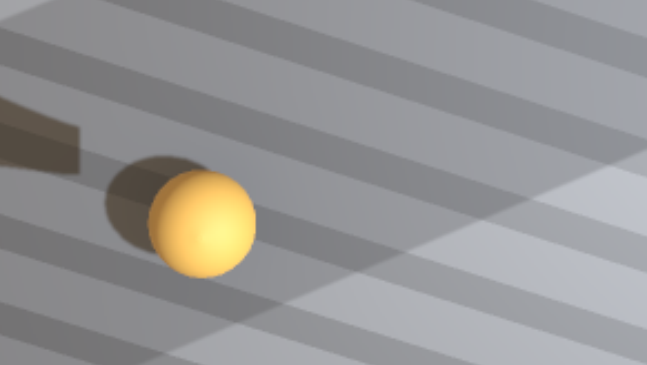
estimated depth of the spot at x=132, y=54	0.252 meters
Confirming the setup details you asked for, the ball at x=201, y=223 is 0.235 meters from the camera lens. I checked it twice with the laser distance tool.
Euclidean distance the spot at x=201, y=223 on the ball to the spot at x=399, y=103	0.061 meters
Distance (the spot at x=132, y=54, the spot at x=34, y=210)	0.049 meters
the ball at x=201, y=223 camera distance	0.235 meters
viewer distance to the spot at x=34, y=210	0.258 meters
